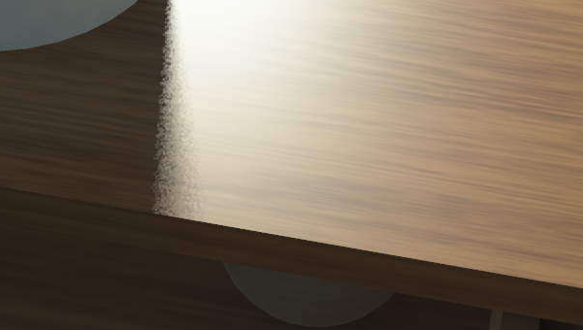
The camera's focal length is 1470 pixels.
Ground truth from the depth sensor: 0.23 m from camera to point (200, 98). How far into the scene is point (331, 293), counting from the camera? about 0.286 m
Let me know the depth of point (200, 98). 0.23 m
